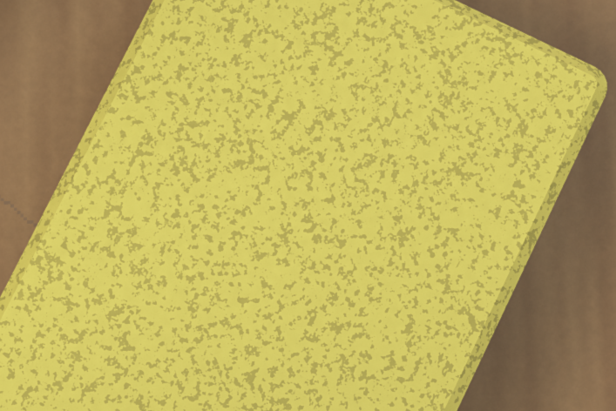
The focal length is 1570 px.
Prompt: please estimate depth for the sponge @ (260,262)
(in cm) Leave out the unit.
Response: 24.2

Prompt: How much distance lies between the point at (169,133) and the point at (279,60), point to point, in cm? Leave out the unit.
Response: 2.1

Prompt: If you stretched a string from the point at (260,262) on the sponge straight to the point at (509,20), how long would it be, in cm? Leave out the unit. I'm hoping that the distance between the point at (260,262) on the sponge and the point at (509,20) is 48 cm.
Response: 7.6

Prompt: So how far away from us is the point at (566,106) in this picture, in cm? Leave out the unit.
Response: 24.5

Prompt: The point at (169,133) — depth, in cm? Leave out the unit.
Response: 24.4

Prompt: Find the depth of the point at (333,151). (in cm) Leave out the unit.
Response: 24.4

